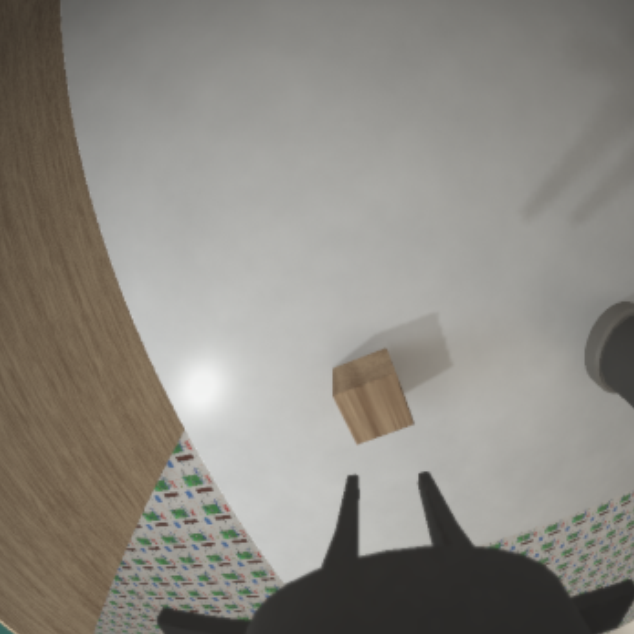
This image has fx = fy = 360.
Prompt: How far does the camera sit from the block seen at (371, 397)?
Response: 236 mm

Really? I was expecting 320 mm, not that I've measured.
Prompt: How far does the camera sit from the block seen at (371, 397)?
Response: 236 mm

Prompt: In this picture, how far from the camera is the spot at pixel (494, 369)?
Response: 275 mm

